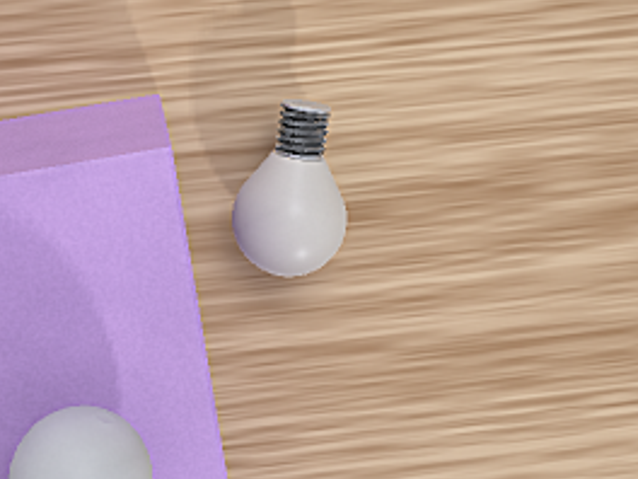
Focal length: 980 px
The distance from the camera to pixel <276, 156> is 22.4 cm.
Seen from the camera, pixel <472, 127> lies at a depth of 24.8 cm.
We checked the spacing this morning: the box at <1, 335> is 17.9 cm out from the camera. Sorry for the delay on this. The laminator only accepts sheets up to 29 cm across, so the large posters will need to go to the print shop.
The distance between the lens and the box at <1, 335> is 17.9 cm.
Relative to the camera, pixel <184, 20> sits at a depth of 22.5 cm.
